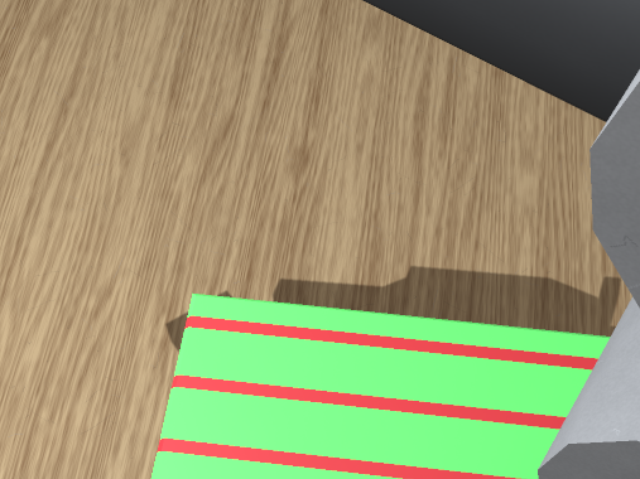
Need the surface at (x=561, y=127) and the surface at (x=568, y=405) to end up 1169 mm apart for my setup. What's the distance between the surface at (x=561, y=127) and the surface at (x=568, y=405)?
993 mm.

